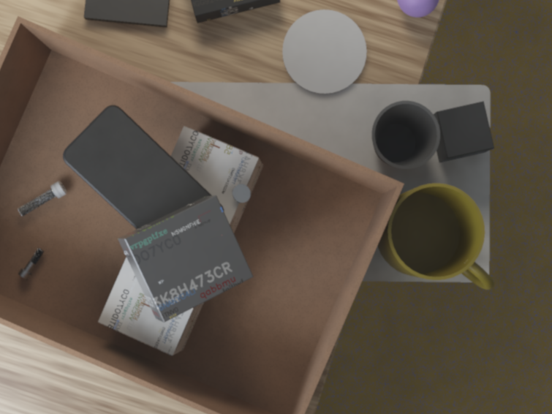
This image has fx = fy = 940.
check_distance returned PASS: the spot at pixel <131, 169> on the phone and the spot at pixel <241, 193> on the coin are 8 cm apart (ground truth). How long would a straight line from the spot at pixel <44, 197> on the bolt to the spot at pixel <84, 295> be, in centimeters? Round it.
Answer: 8 cm
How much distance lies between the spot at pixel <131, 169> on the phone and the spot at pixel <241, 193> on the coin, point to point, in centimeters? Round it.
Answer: 8 cm
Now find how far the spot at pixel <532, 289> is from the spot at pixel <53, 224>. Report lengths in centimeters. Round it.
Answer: 73 cm
